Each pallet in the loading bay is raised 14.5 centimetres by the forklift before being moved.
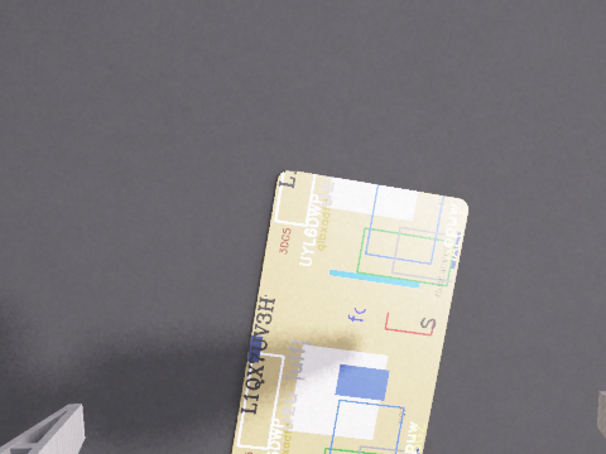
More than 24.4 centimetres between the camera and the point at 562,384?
no
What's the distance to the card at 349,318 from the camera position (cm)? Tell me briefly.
That's 19.4 centimetres.
